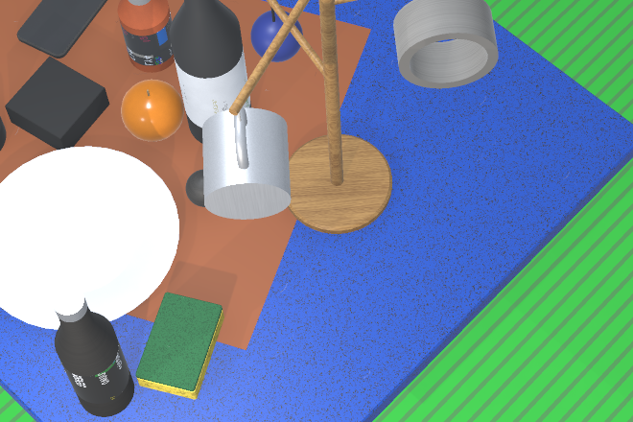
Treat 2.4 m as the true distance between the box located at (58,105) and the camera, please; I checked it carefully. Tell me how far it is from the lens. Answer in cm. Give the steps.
Depth ≈ 240.0 cm (from the question)
So the depth is 240.0 cm.
